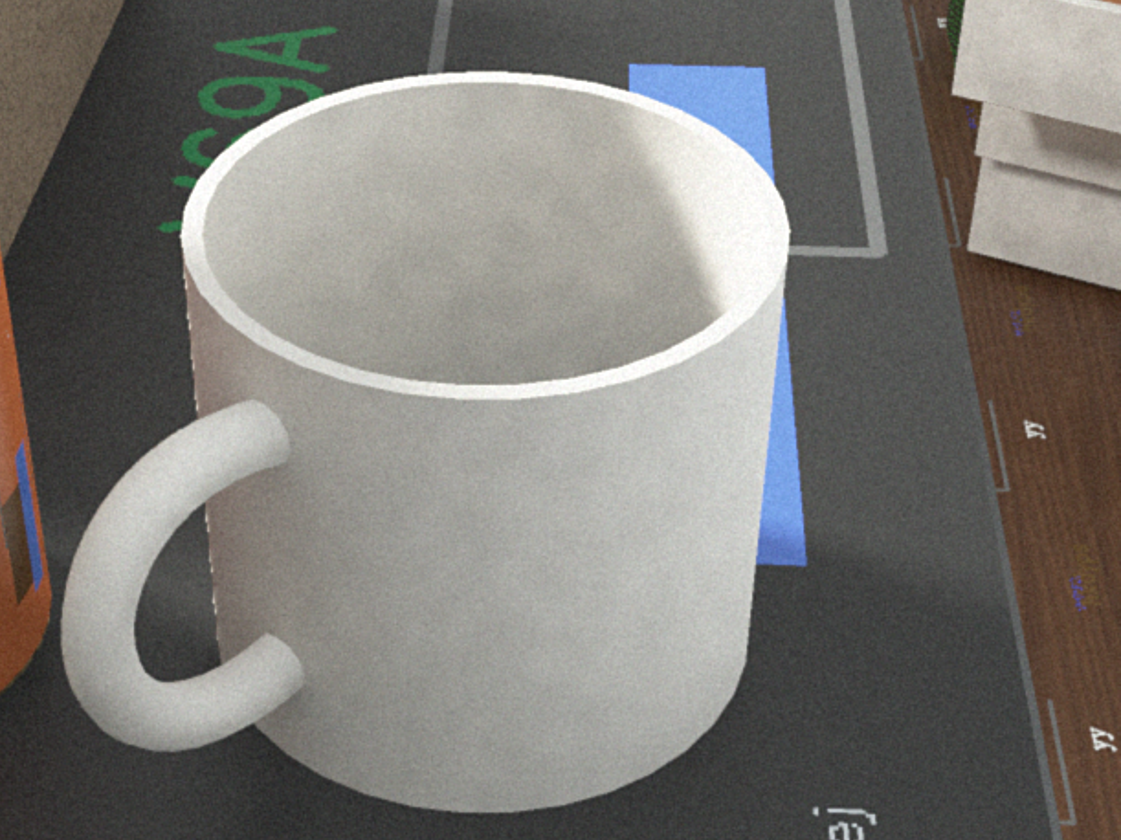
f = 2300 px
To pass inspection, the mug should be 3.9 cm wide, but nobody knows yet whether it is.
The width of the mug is 8.5 cm.
